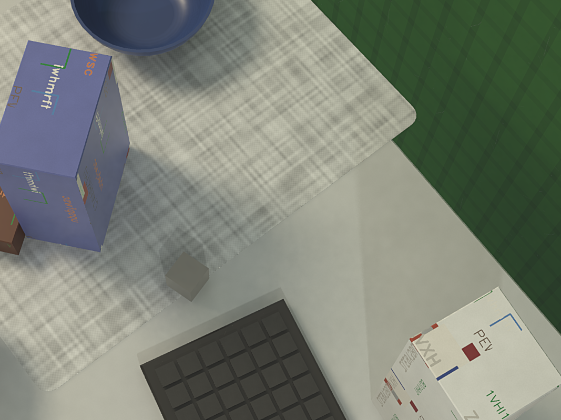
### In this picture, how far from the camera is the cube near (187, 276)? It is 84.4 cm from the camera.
84.4 cm

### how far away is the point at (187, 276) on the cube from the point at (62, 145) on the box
Approximately 16.6 cm

